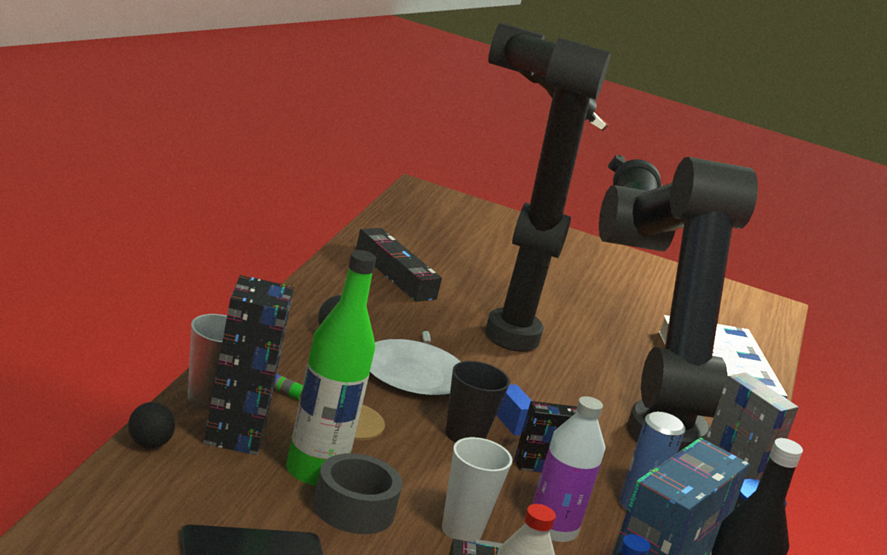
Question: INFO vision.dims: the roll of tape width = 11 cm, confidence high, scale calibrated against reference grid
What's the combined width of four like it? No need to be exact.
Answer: 44 cm

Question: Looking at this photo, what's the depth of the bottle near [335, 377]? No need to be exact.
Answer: 199 cm

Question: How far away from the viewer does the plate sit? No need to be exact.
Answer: 243 cm

